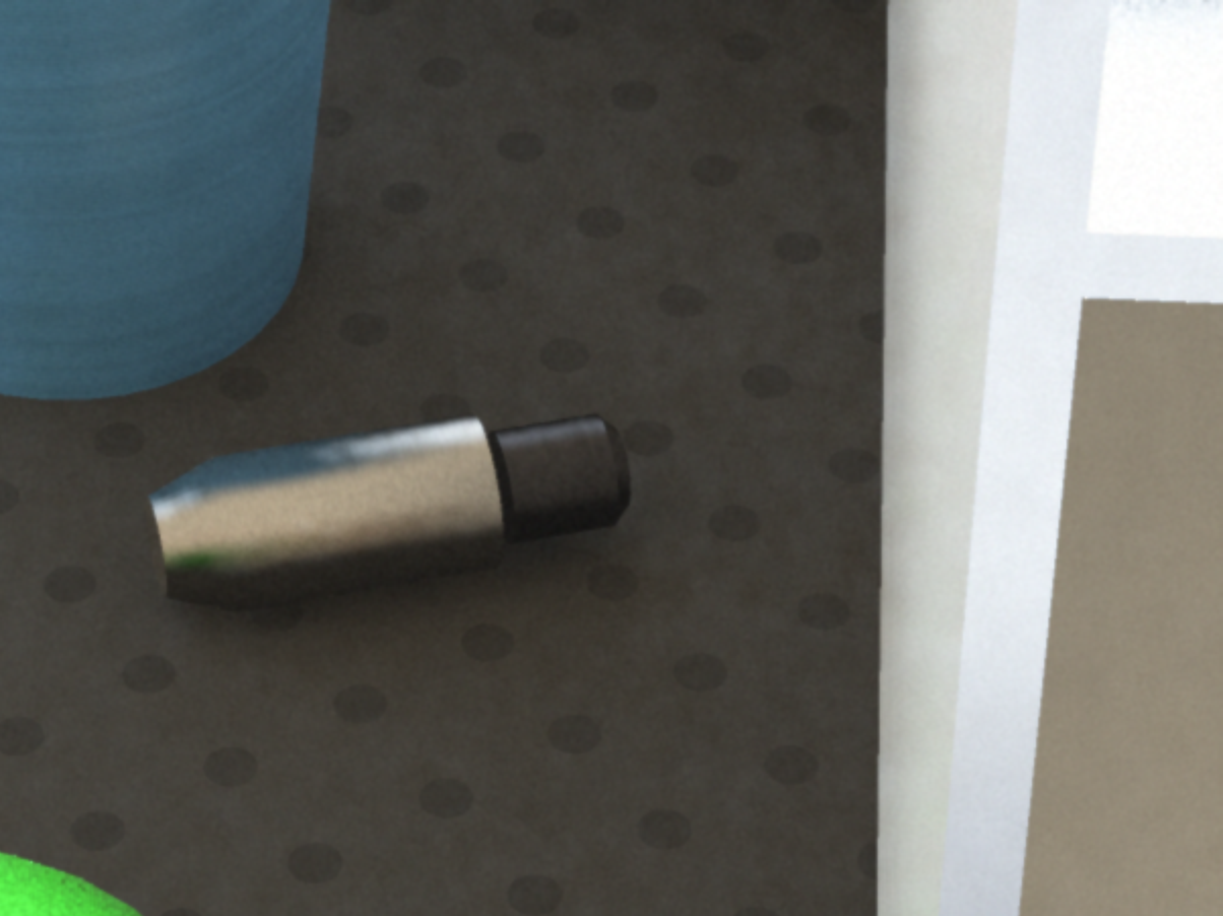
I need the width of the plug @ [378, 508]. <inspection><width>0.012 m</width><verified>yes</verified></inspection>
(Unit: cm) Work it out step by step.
True size = 1.2 cm (given)
So the width is 1.2 cm.
